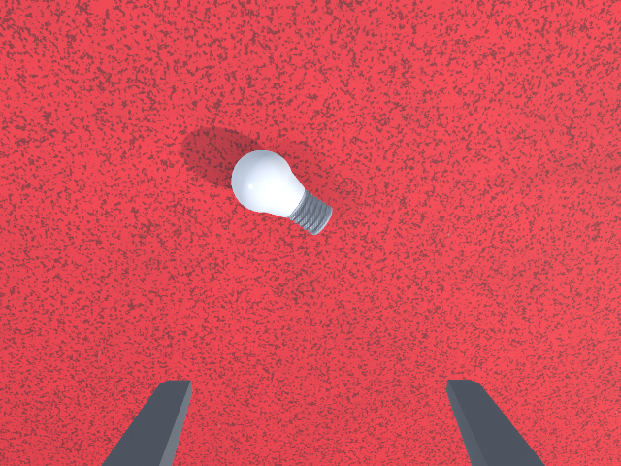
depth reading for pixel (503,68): 227 millimeters.
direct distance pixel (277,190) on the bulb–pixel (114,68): 91 millimeters.
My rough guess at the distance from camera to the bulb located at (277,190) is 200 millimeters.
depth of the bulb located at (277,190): 216 millimeters.
